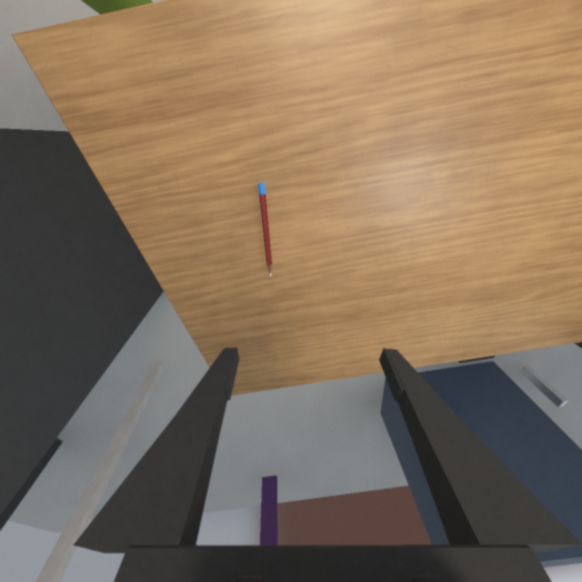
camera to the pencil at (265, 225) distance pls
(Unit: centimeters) 25.4 centimeters.
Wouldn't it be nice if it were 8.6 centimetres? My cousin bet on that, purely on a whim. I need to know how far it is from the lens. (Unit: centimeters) 25.4 centimeters.
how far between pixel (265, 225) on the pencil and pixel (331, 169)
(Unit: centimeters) 9.1 centimeters.
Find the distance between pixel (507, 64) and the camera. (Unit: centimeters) 19.6 centimeters.
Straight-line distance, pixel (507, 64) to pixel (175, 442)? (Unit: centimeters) 35.9 centimeters.
